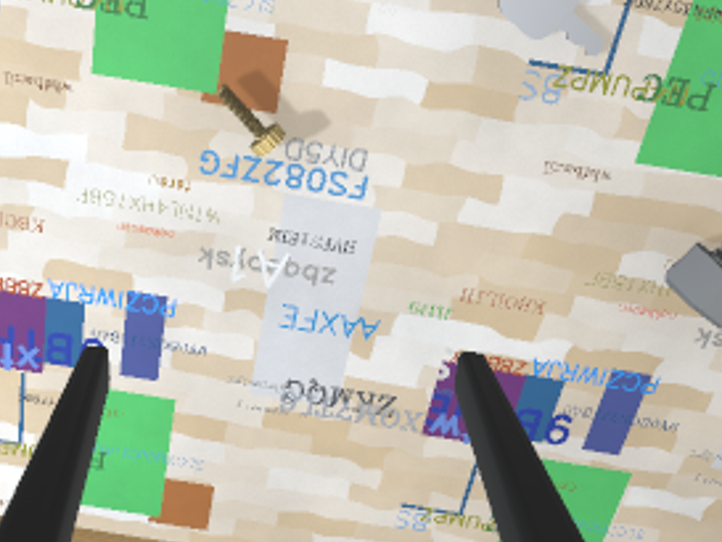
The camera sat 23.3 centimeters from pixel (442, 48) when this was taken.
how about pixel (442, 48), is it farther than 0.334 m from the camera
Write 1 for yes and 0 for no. 0
